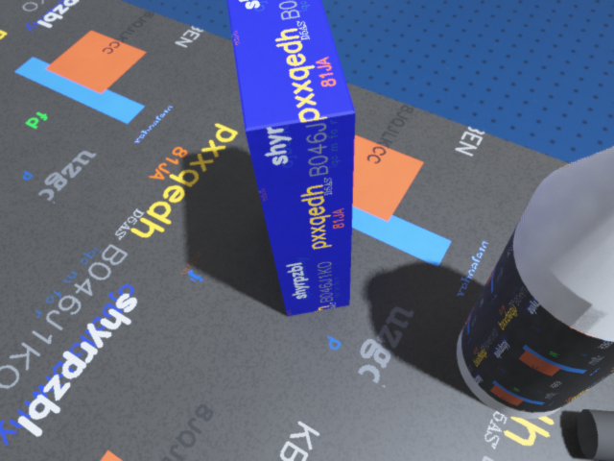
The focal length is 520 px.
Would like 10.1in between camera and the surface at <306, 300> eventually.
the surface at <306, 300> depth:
12.4in
